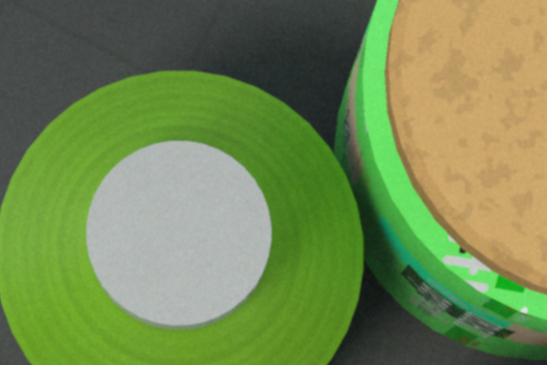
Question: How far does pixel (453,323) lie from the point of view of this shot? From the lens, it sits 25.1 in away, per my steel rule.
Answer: 25.1 in

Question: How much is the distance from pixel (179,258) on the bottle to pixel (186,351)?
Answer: 1 in

